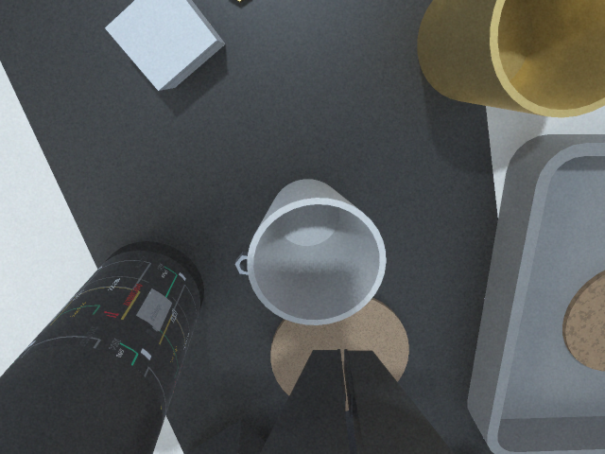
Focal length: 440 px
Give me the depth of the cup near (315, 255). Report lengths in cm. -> 26.8
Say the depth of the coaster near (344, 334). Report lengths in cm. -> 30.3
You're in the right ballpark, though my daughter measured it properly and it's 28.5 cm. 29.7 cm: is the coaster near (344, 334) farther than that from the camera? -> No
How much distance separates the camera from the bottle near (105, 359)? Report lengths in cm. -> 16.1
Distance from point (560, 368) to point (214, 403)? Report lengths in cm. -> 24.1
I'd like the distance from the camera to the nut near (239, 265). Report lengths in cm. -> 26.2
